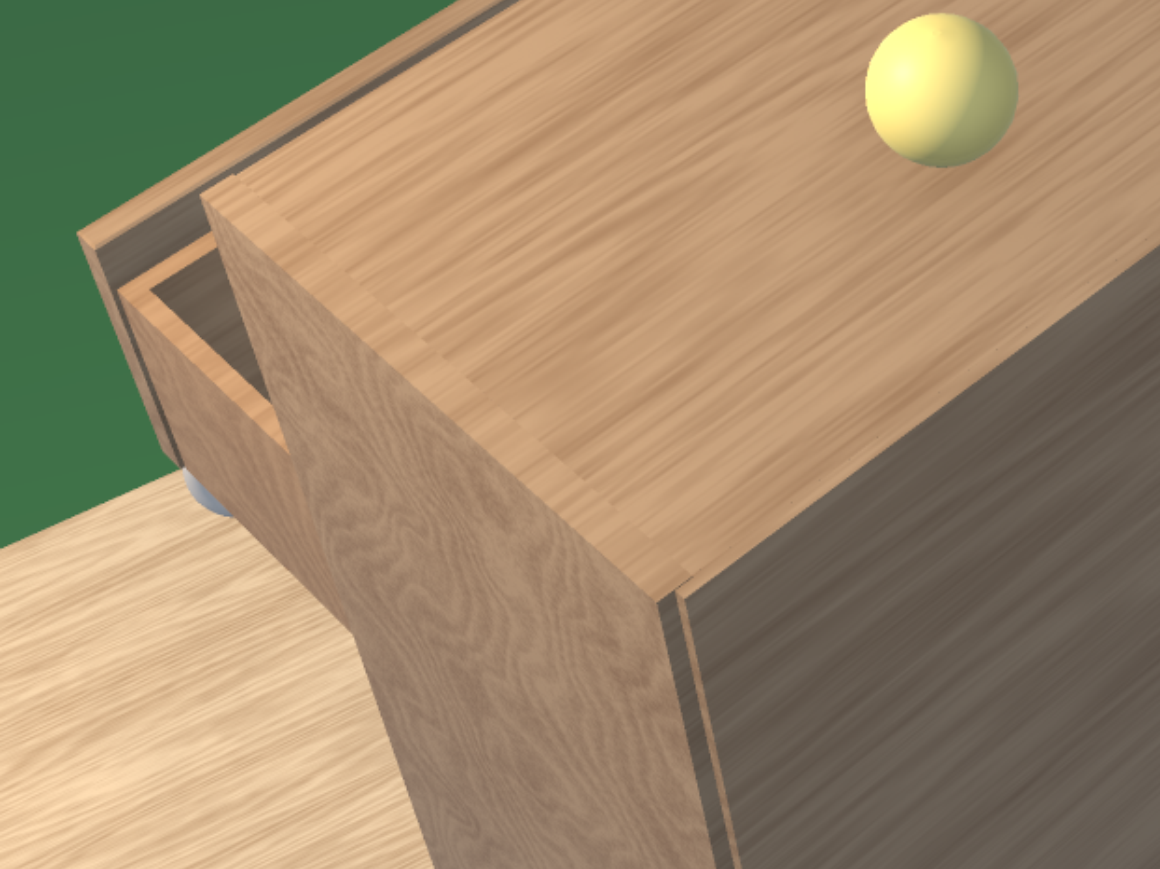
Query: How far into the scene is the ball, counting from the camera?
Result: 75.1 cm
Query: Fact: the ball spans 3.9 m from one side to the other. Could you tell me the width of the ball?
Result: Roughly 3.9 cm. The 3.9 m figure must have the wrong number or unit.
